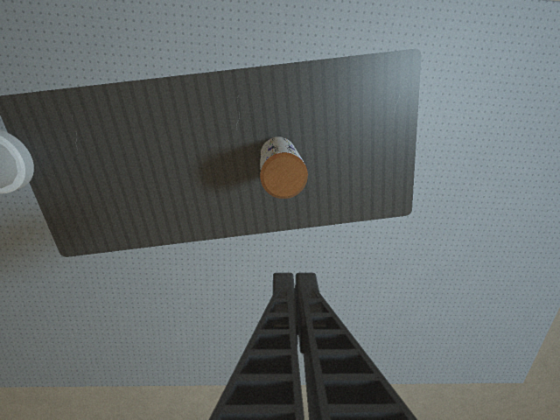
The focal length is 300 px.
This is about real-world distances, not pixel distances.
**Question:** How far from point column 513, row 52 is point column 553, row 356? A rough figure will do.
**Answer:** 221 cm.

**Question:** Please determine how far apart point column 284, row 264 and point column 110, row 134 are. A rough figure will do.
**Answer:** 34 cm.

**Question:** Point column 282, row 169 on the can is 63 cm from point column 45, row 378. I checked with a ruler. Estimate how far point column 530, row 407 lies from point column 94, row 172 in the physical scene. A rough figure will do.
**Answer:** 271 cm.

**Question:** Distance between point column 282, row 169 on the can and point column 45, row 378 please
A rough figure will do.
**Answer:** 63 cm.

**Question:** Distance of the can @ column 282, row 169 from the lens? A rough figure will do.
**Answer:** 32 cm.

